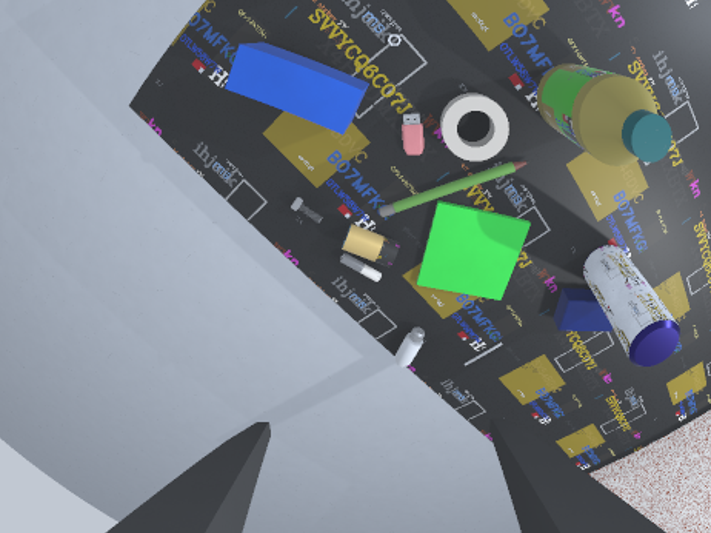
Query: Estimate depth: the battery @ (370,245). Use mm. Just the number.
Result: 379
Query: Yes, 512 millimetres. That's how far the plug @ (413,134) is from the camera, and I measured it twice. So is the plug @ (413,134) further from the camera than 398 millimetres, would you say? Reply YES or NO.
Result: YES
